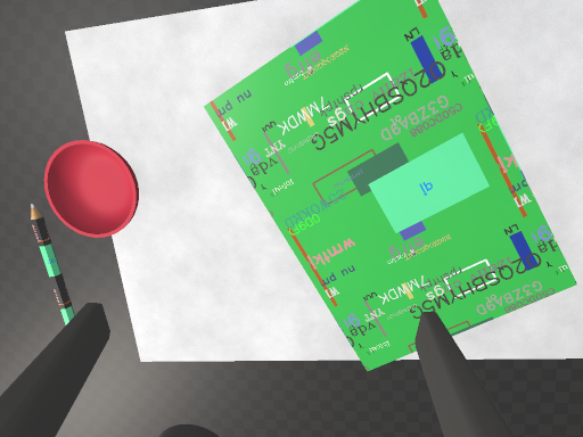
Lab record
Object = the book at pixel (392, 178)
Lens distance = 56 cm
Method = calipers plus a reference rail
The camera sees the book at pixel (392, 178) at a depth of 56 cm.
